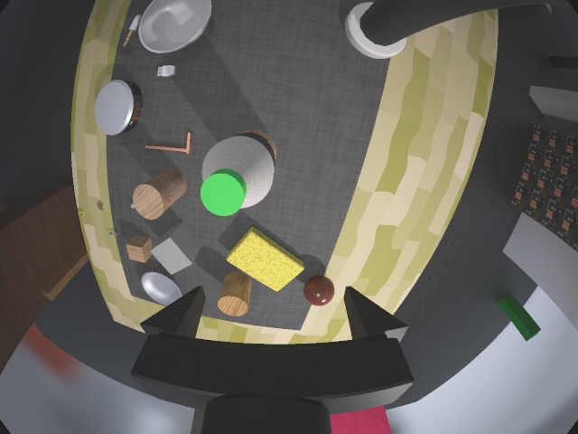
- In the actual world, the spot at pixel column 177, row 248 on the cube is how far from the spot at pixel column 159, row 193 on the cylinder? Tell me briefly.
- It comes to 10 centimeters.
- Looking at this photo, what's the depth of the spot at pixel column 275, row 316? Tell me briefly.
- 44.6 centimeters or so.
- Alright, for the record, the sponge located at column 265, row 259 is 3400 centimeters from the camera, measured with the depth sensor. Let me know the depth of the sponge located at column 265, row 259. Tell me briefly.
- Roughly 34.5 centimeters. The 3400 centimeters figure must have the wrong number or unit.
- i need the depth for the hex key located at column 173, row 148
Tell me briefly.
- Around 28 centimeters.
